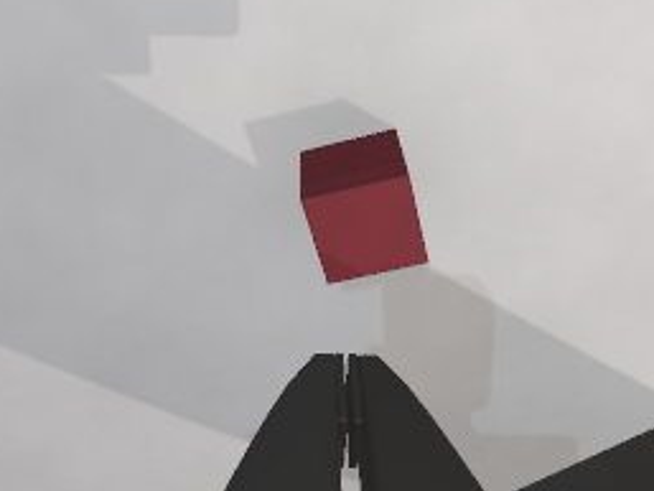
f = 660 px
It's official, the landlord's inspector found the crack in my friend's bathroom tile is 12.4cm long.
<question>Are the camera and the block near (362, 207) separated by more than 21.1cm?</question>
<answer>no</answer>
